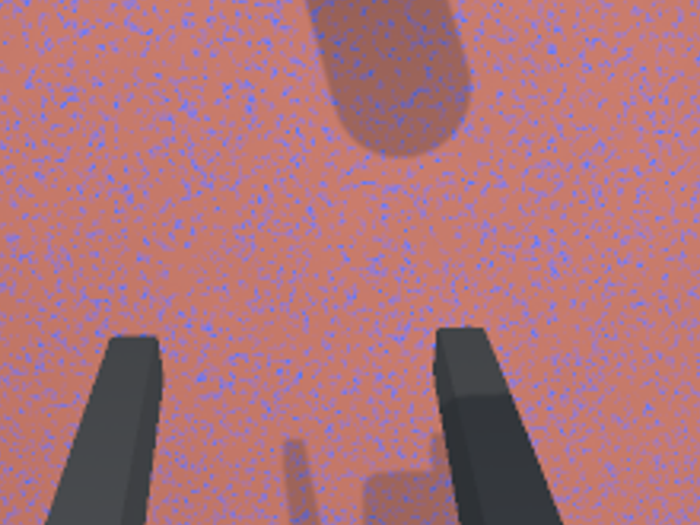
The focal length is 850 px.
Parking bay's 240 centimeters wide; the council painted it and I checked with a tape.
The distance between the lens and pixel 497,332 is 27.8 centimeters.
